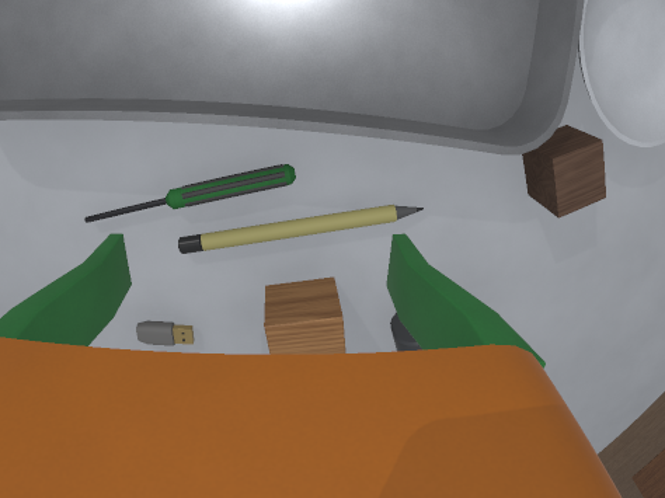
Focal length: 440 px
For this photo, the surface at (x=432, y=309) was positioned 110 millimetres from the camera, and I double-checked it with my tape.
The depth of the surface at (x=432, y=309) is 110 millimetres.
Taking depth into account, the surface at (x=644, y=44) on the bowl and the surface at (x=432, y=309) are 188 millimetres apart.
